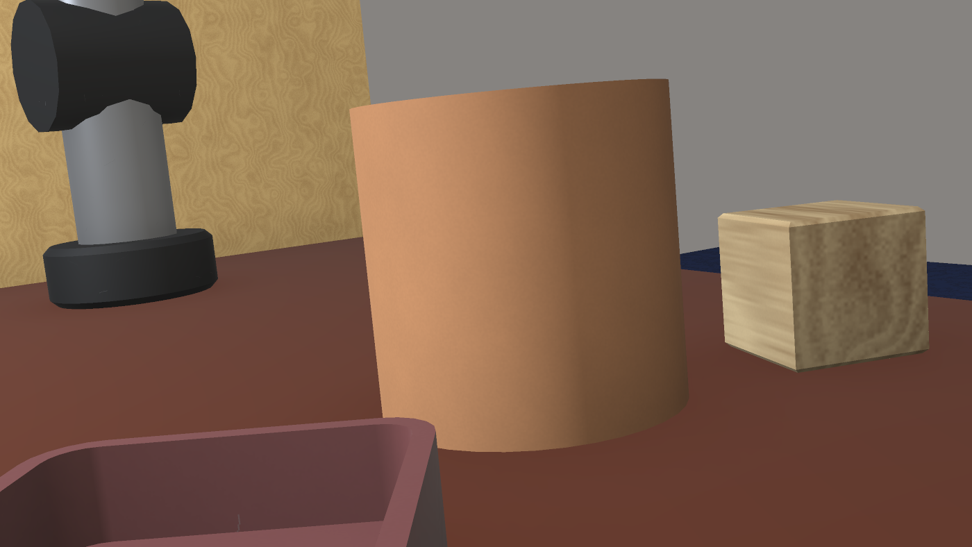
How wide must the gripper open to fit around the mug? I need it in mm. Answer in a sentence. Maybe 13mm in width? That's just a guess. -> It measures about 84mm.
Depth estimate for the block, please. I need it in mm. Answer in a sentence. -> The block sits about 296mm away.
